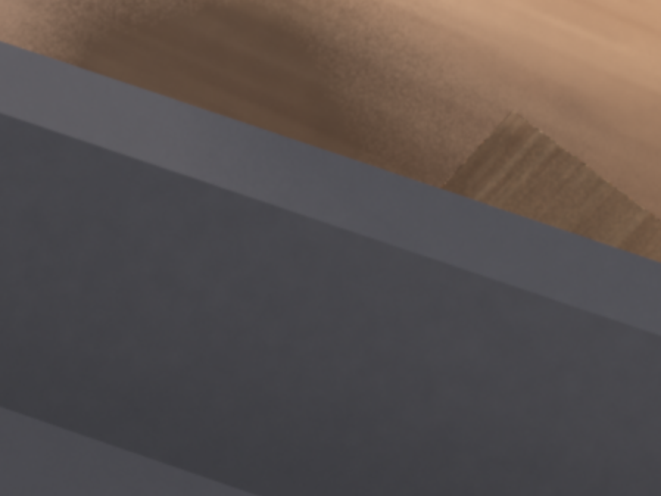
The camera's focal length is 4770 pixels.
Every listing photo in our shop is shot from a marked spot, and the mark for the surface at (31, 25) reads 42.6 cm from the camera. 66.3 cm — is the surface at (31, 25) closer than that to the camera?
Yes

